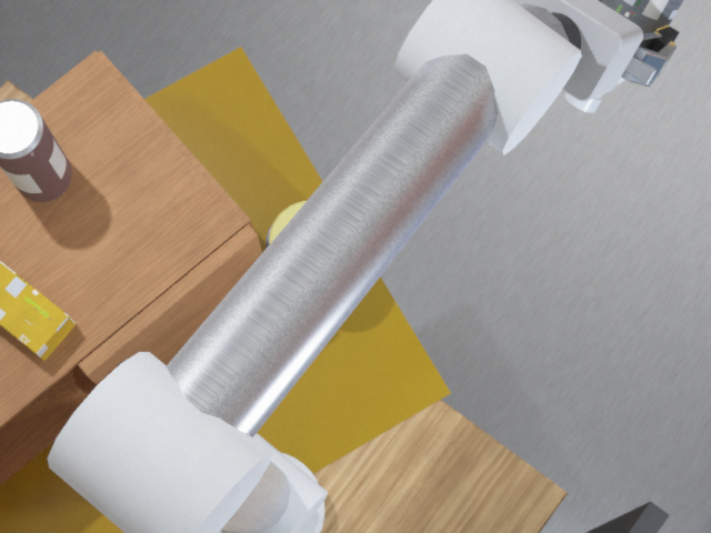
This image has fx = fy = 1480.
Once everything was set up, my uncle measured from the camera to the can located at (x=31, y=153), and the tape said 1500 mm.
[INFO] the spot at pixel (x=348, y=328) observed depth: 1829 mm
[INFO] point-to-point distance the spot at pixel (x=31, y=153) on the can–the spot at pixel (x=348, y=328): 497 mm
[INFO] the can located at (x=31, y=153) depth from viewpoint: 1500 mm
